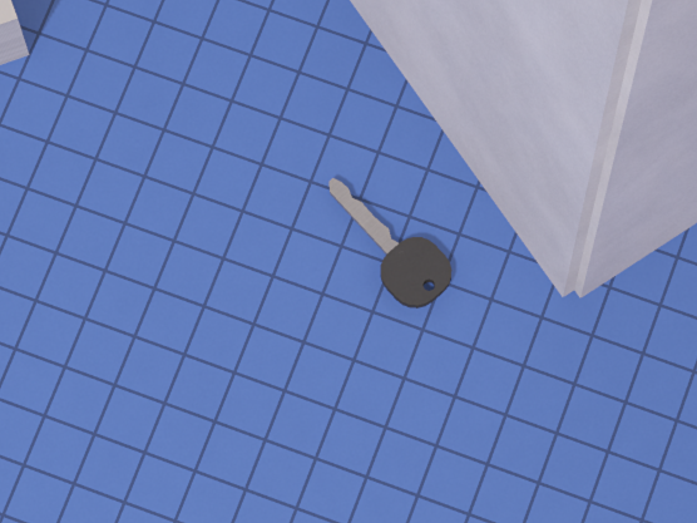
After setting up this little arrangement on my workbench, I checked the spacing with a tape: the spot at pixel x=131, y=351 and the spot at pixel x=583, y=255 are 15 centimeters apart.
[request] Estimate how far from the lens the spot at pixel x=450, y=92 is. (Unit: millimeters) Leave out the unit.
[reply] 897
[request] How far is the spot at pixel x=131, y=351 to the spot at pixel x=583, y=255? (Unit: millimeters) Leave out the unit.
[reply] 150
